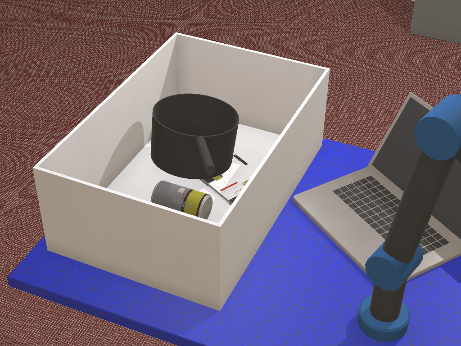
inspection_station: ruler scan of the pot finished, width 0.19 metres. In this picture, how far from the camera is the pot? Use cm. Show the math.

Real span ≈ 19.0 cm (from the question)
Edge pixels: (151, 134), (235, 138)
Span in pixels = √((235 - 151)² + (138 - 134)²) = 84 px
Focal length ≈ 800 px
Distance from the camera = focal length · real span / span in pixels = 800 · 19.0 / 84 = 181.0 cm
